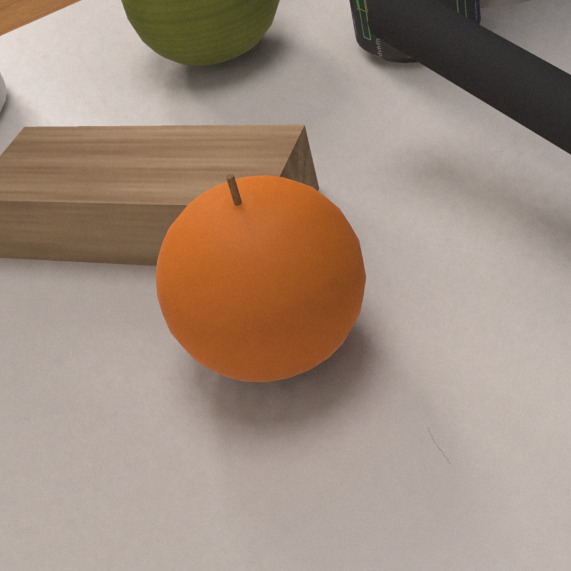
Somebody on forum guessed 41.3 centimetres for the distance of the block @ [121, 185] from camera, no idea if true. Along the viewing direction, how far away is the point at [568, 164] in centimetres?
36.5 centimetres
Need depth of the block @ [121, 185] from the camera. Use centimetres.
36.2 centimetres
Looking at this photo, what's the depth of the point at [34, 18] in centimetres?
235.2 centimetres
